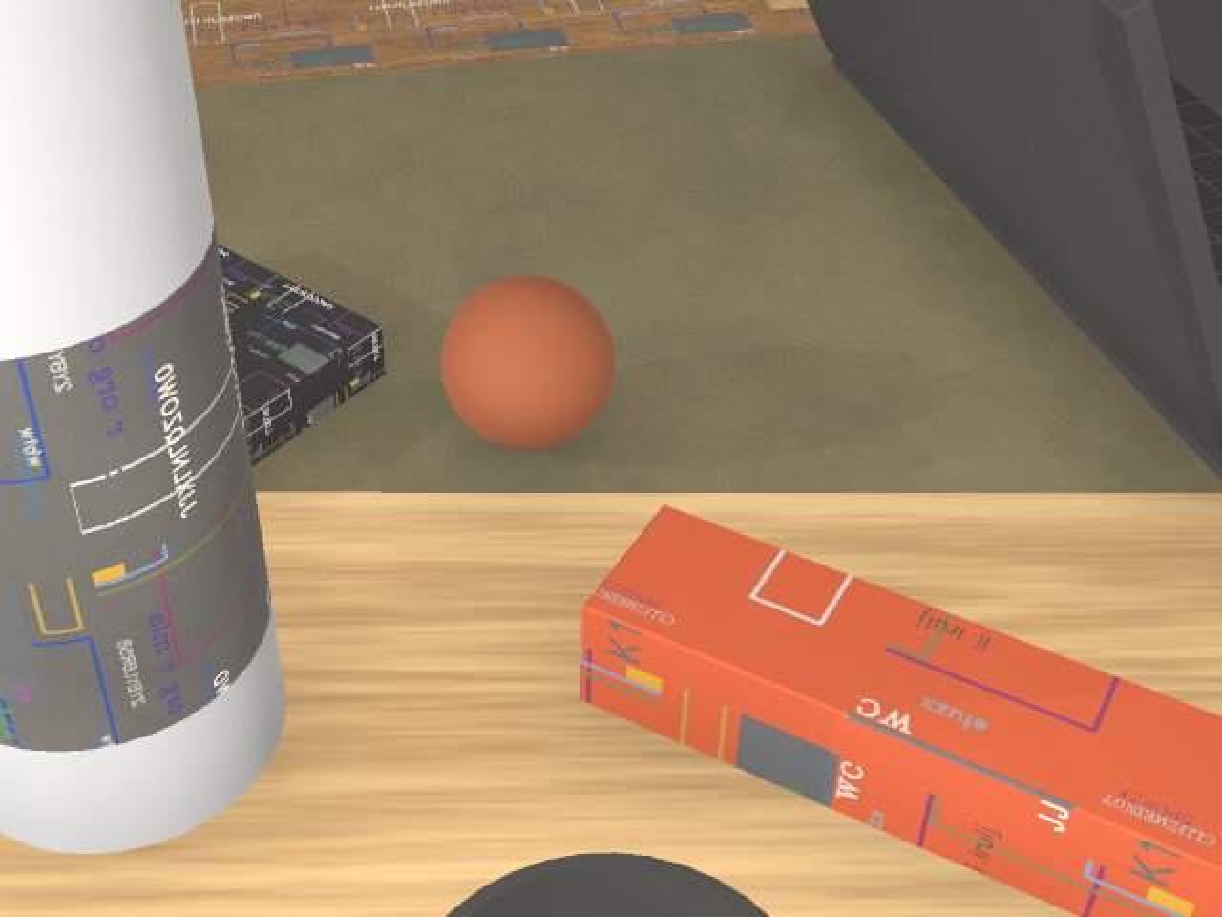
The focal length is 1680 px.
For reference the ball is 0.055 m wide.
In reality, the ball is 0.055 m wide.
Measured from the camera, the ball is 0.523 m away.
